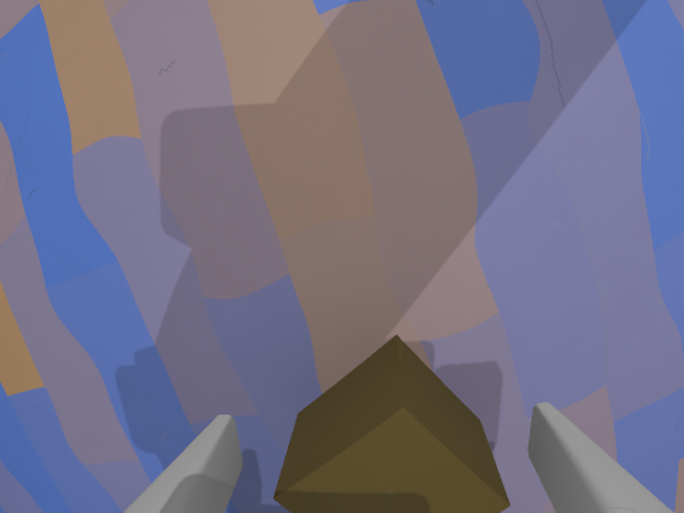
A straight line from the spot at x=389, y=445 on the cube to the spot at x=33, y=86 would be 160 millimetres long.
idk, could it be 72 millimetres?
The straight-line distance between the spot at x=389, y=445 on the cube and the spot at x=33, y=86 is 160 millimetres.
